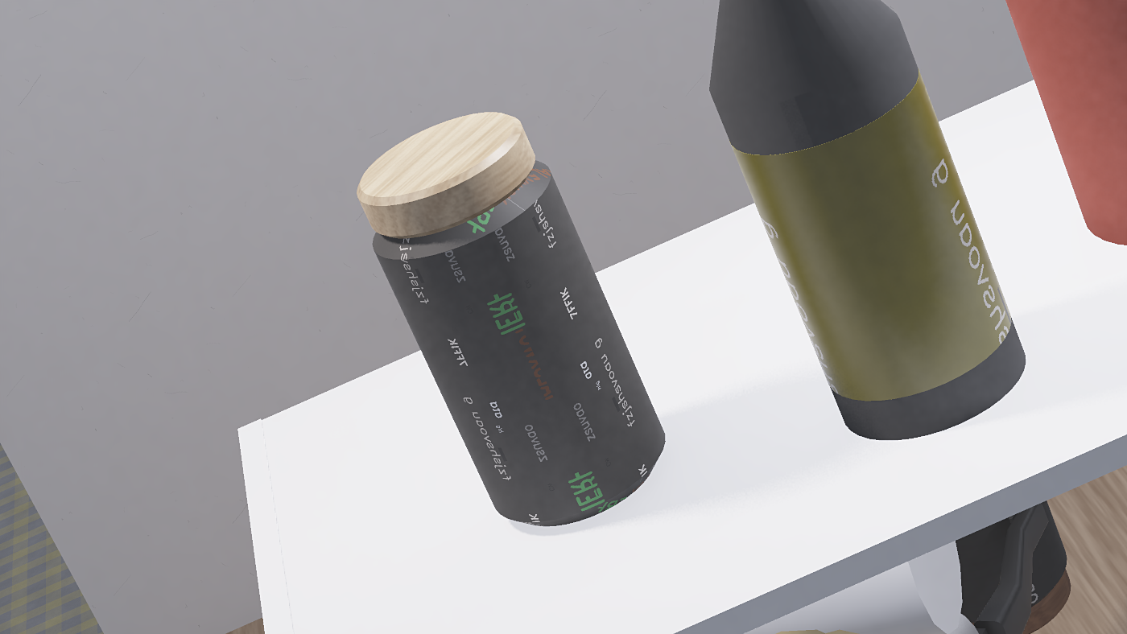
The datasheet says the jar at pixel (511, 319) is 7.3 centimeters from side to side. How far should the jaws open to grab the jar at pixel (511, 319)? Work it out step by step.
Physical span ≈ 7.3 cm (your figure)
There's nothing to calculate: the width is 7.3 cm.
